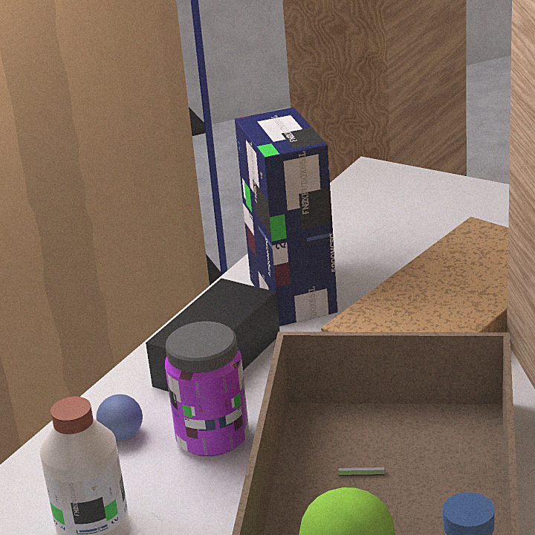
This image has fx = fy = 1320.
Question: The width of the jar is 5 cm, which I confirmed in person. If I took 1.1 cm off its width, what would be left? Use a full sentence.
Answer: That would be 3.9 cm.

